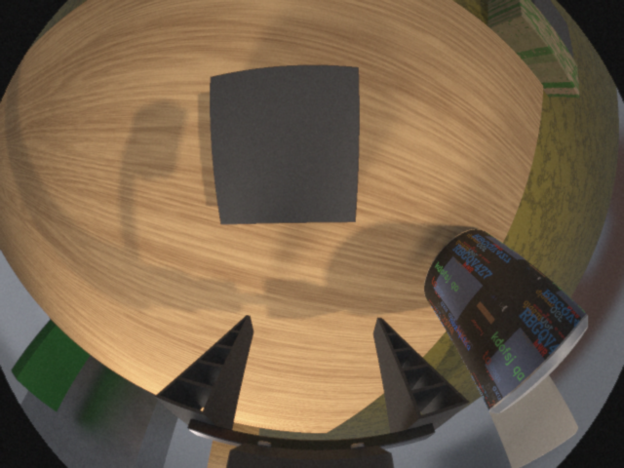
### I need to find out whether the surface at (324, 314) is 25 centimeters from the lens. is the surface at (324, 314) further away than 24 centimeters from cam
No.

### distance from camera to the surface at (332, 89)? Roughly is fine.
Approximately 7 centimeters.

